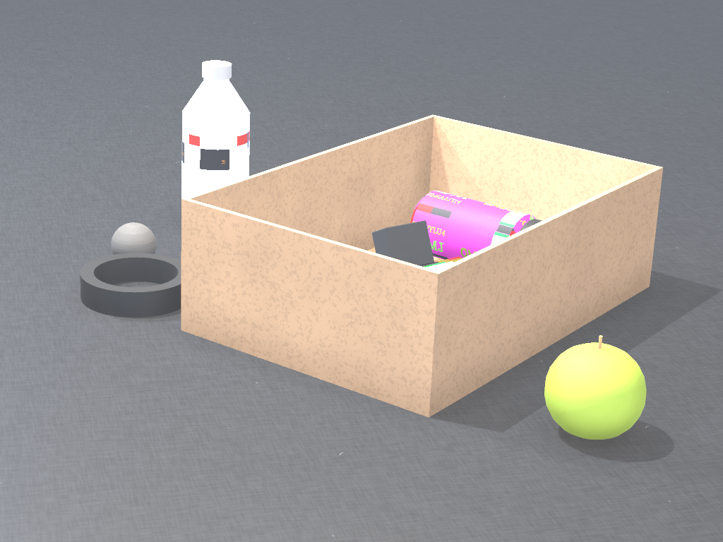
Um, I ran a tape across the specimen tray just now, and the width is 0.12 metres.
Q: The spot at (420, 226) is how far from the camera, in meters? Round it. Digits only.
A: 1.4
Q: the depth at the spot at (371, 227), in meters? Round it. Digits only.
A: 1.6
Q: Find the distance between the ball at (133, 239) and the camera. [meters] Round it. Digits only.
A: 1.5
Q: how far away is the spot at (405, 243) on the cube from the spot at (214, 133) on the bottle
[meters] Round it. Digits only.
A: 0.3
